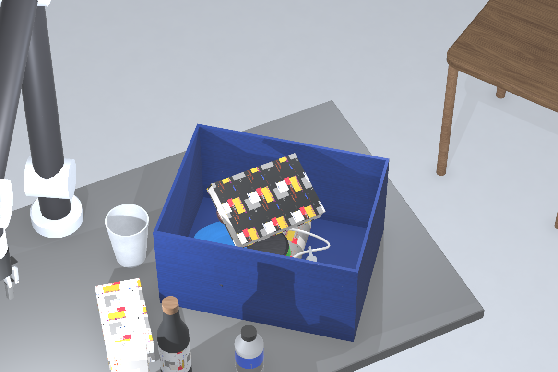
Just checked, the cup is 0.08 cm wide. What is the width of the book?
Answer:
0.14m
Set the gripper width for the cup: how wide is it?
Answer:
It looks closer to 0.08m, so I'd double-check that 0.08 cm.
